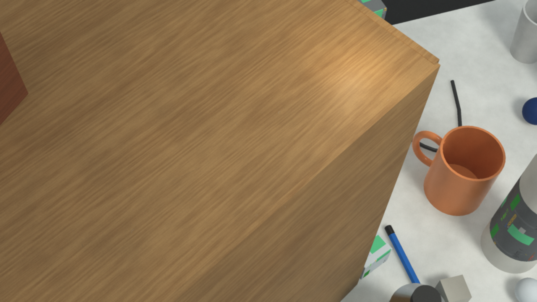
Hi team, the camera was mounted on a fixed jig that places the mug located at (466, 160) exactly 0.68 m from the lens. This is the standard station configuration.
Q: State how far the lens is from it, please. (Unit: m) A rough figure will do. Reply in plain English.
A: Along the camera's viewing axis, the mug located at (466, 160) is 0.68 m out.
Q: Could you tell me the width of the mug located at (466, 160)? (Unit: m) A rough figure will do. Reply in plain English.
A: The span of the mug located at (466, 160) from edge to edge is 0.07 m.
